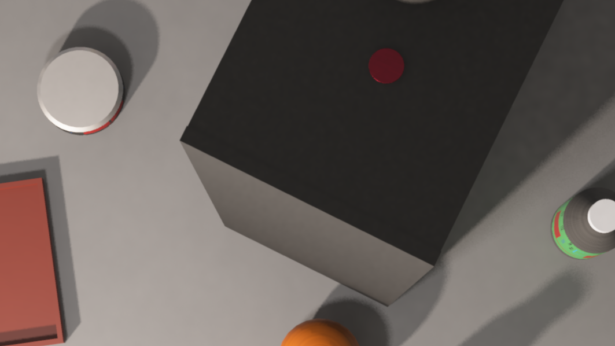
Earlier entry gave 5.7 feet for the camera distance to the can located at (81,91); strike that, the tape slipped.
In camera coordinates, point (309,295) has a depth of 6.6 feet.
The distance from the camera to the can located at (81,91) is 6.6 feet.
